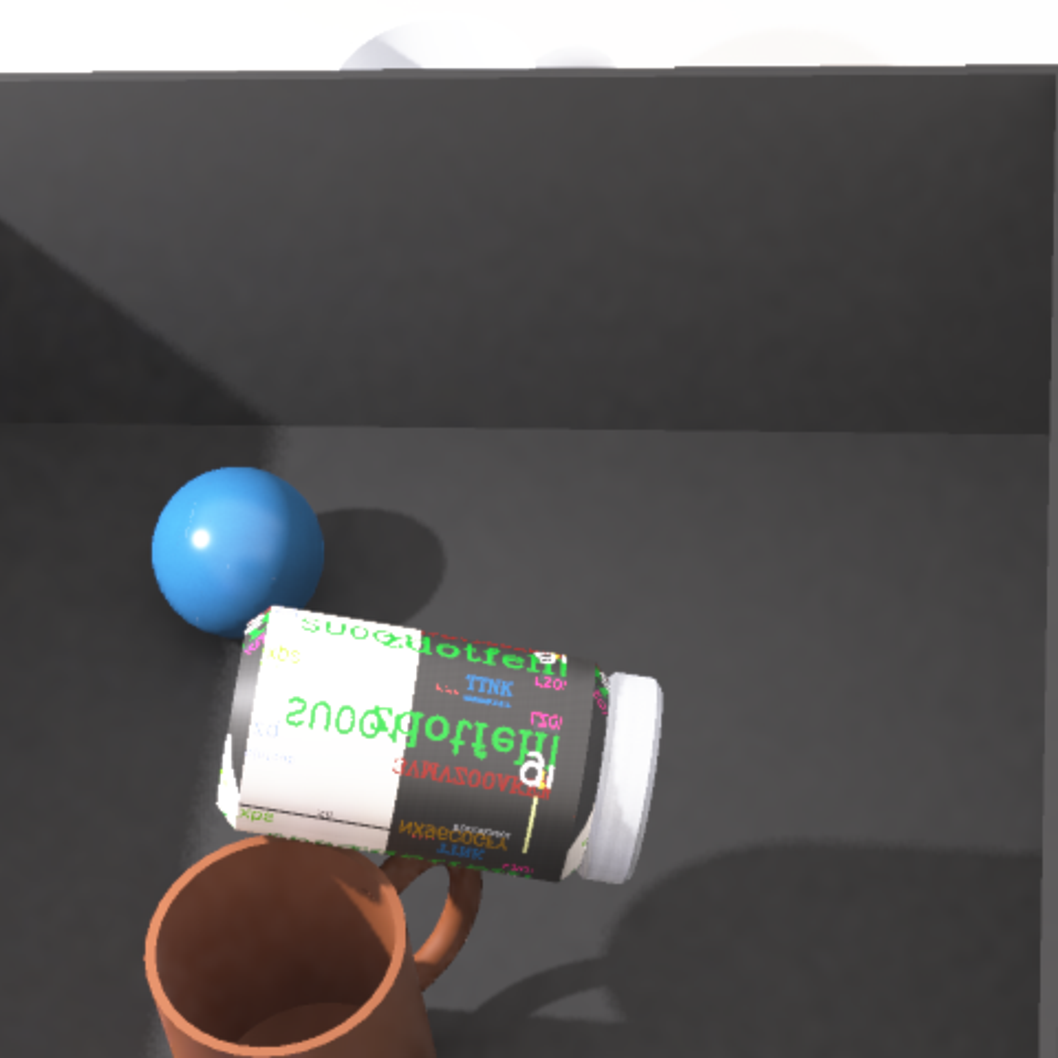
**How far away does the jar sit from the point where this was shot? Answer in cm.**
About 99.8 centimetres.

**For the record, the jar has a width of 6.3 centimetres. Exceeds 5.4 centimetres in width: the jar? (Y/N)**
Y.

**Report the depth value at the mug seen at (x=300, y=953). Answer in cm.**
108 centimetres from the camera.

